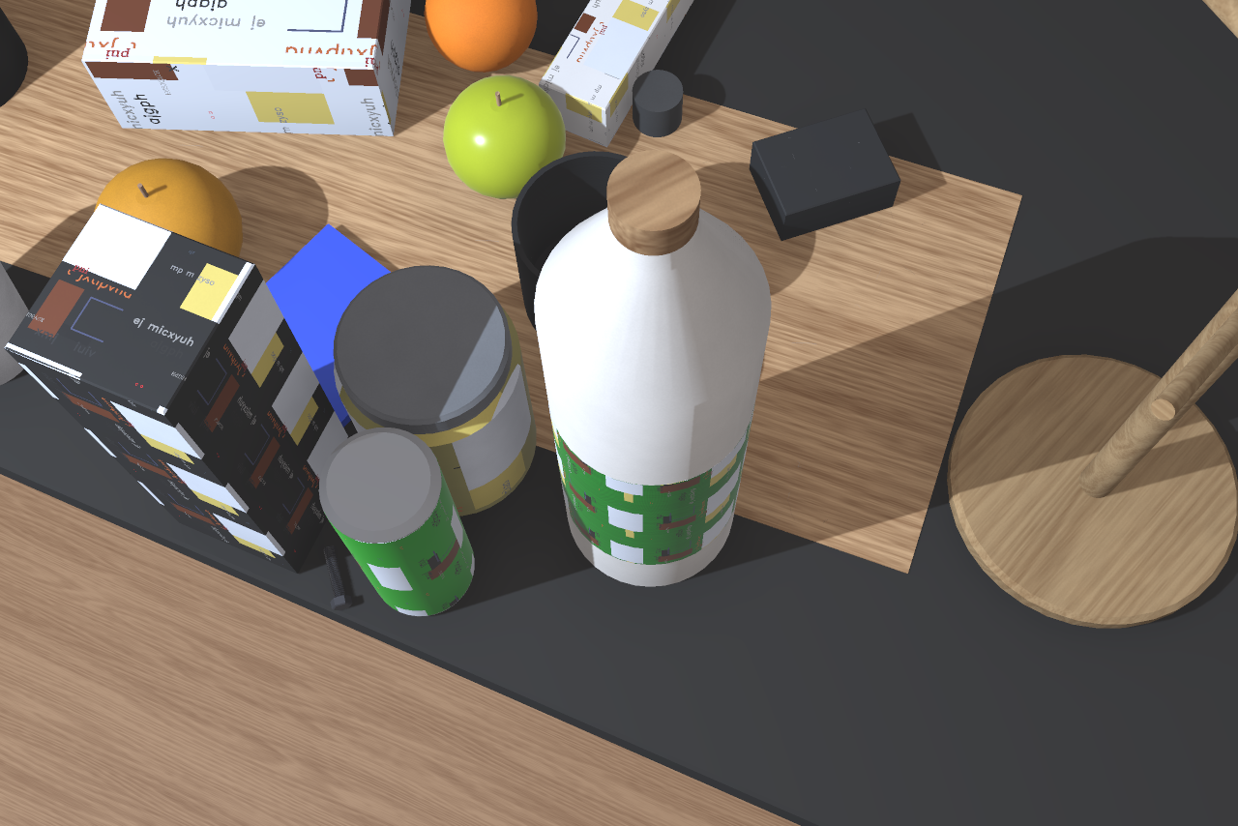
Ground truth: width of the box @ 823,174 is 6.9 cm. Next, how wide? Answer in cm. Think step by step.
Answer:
True span = 6.9 cm, as given
There's nothing to calculate: the width is 6.9 cm.
